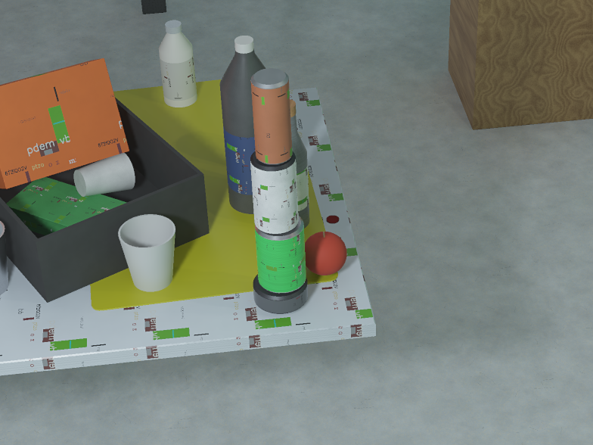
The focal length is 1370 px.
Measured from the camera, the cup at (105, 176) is 7.5 ft away.
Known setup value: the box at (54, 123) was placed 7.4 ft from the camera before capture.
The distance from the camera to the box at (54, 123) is 7.4 ft.
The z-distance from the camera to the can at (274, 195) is 6.5 ft.
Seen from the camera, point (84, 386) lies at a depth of 9.9 ft.
